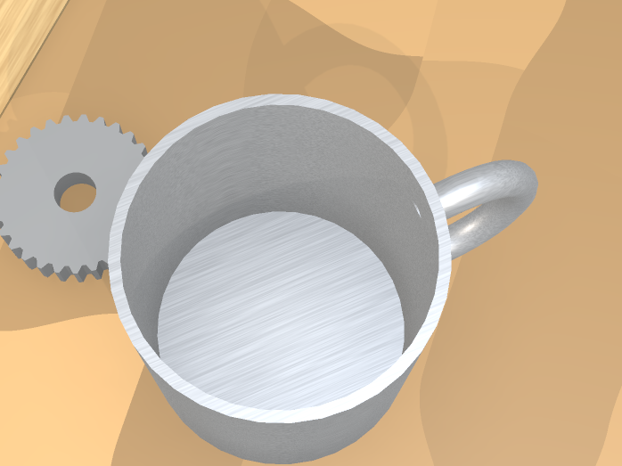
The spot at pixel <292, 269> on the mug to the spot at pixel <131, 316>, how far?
Roughly 0.1 m
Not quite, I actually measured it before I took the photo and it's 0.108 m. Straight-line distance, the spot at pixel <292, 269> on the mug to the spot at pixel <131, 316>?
0.108 m
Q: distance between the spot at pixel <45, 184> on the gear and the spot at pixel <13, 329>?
Roughly 0.051 m
